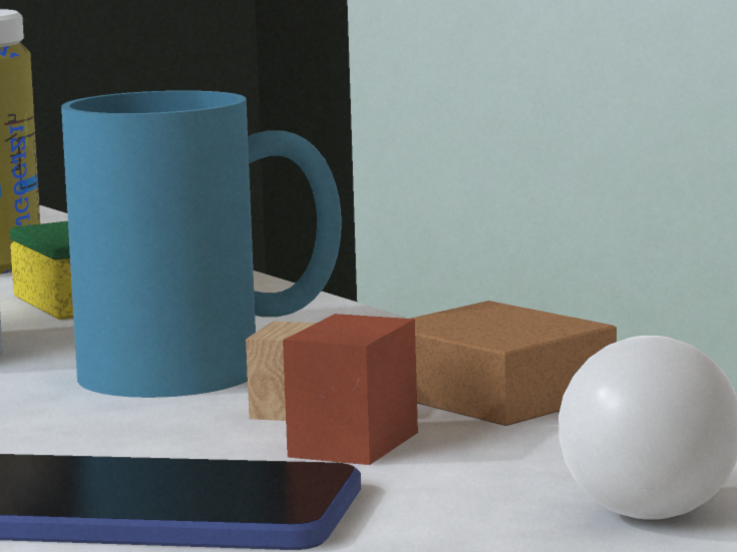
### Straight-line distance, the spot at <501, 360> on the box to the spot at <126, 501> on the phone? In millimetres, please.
About 164 mm.

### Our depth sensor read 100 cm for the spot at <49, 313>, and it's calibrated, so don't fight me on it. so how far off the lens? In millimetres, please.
1000 mm.

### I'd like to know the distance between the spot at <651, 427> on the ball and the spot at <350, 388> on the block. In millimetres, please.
Straight line: 128 mm.

